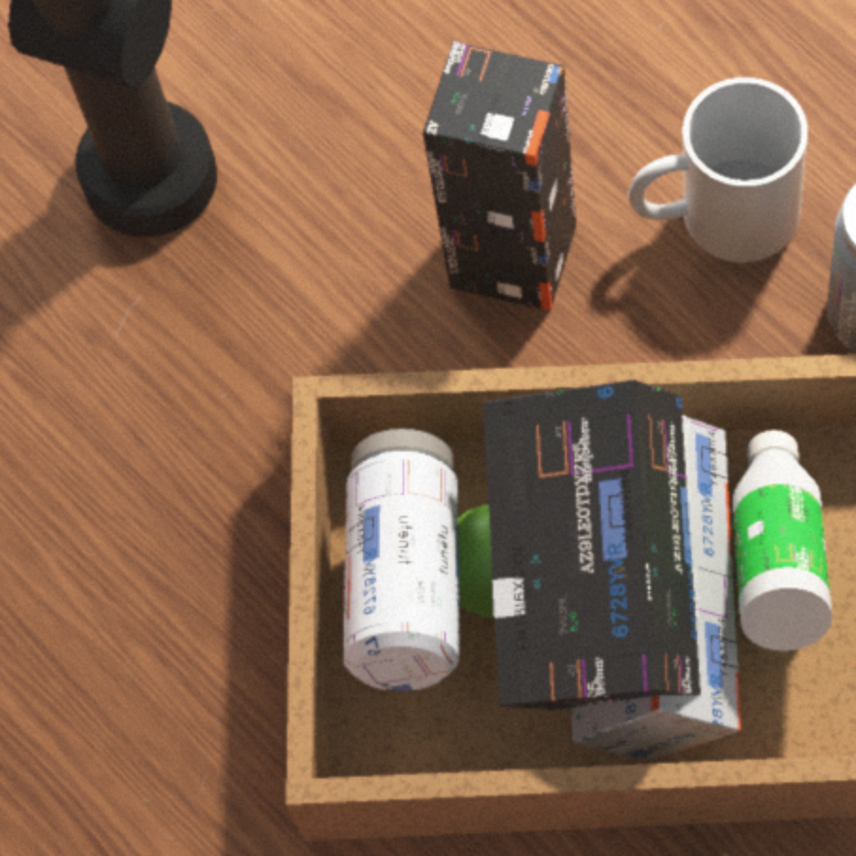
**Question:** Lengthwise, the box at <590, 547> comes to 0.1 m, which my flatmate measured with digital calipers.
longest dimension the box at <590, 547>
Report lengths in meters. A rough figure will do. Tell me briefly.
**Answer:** It's 0.1 m long.

